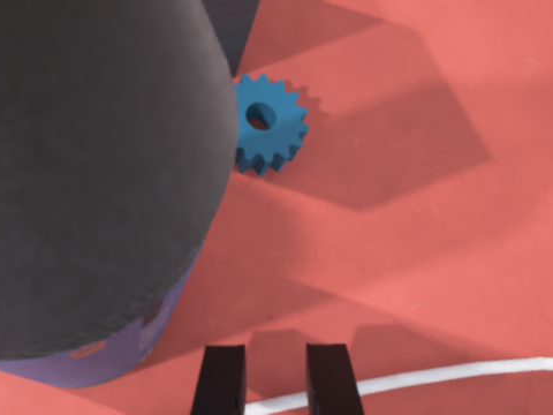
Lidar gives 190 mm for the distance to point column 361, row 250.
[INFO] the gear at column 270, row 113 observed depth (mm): 190
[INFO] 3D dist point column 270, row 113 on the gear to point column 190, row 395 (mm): 95
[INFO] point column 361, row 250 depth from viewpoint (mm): 190
